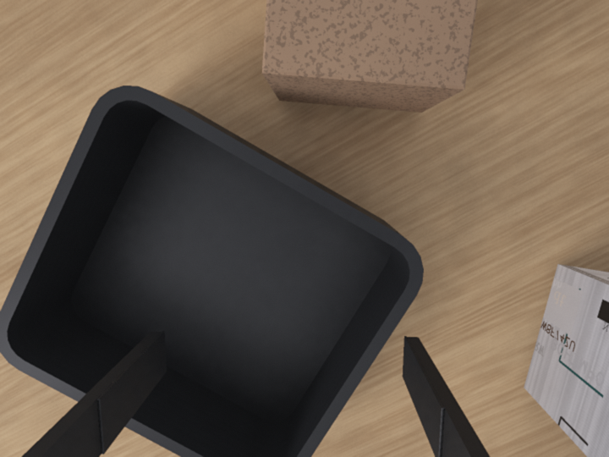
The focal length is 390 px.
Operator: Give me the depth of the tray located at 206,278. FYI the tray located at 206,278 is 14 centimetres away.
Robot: According to the information above, 14 centimetres.
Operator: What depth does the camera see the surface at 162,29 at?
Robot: The camera is 12.9 centimetres from the surface at 162,29.
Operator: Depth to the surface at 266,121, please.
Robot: 13.3 centimetres from the camera.
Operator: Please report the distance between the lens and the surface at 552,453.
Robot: The depth is 14.8 centimetres.
